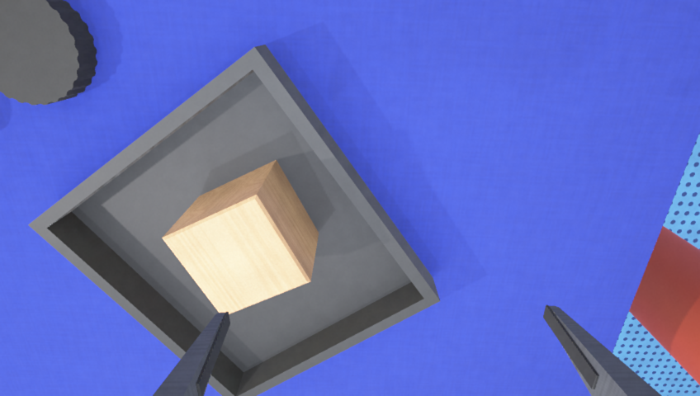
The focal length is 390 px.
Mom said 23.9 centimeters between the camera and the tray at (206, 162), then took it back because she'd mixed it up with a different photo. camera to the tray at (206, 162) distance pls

About 21.3 centimeters.

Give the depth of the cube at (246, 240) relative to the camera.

17.5 centimeters, roughly.

